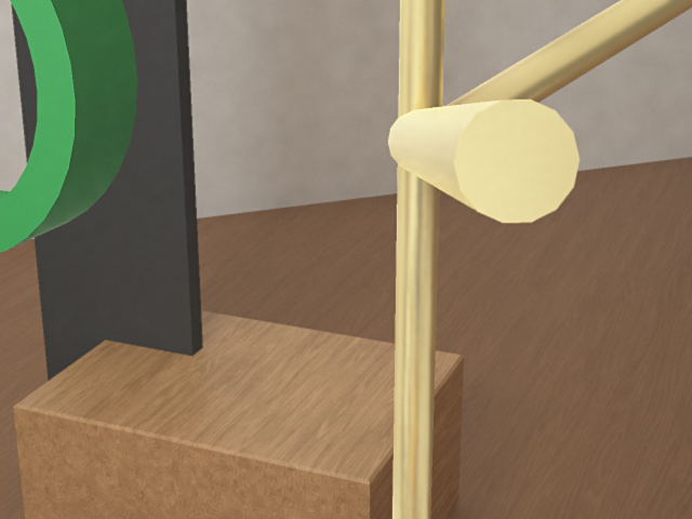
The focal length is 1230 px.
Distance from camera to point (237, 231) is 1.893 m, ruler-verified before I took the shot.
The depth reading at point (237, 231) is 1.893 m.
